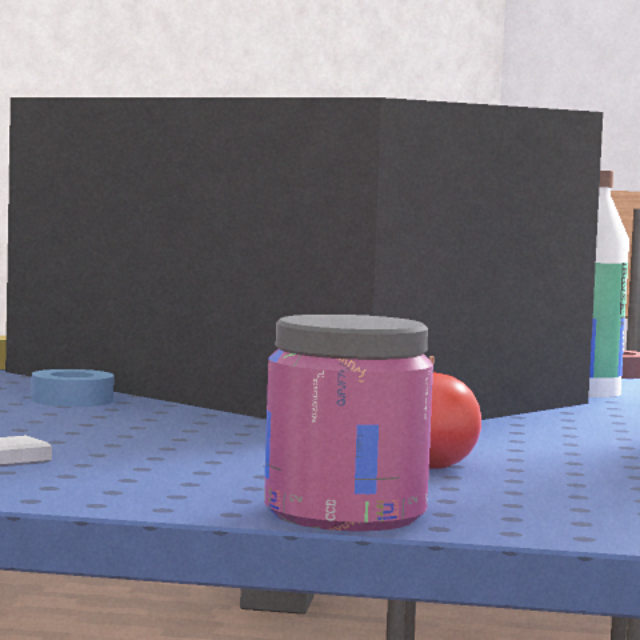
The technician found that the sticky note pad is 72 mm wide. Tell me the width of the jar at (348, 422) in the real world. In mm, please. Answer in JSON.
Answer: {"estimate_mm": 81}
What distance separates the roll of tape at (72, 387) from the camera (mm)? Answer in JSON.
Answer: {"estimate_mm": 1205}
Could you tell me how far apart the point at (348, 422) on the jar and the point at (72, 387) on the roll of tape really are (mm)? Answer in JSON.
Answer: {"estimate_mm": 415}
